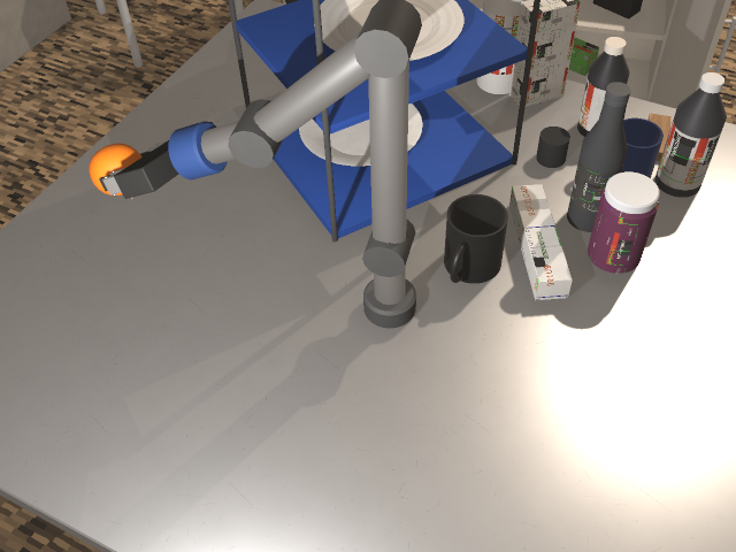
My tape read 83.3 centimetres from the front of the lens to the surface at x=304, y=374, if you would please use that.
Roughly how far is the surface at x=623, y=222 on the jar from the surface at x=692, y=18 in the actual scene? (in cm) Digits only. 102.4
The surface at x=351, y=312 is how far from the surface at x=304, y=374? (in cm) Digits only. 9.1
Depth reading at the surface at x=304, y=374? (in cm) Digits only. 83.3
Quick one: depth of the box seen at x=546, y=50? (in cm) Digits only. 104.5
